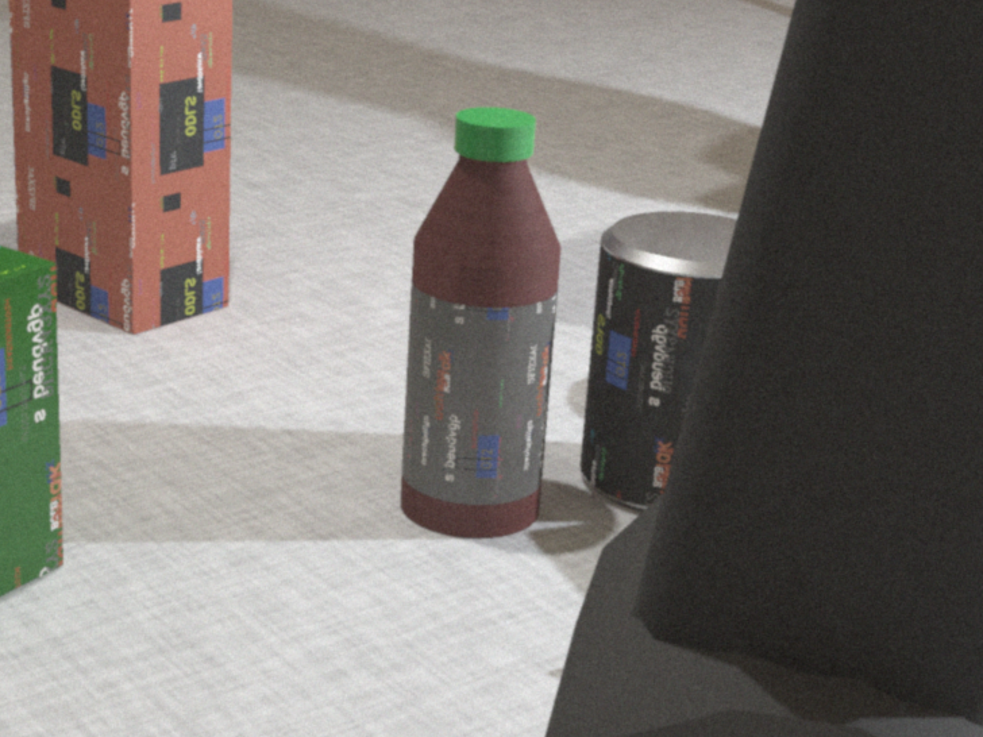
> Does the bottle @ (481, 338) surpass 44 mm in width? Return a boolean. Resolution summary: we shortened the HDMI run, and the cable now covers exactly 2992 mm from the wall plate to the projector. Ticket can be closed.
true
